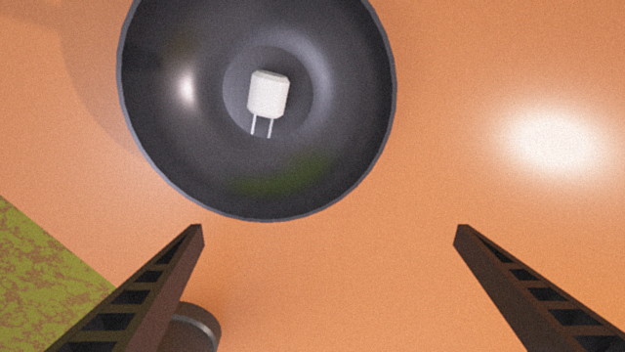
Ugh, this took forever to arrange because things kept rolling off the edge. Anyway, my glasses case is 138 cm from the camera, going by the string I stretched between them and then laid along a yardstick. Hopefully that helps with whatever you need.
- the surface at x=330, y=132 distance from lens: 23 cm
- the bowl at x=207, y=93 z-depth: 22 cm
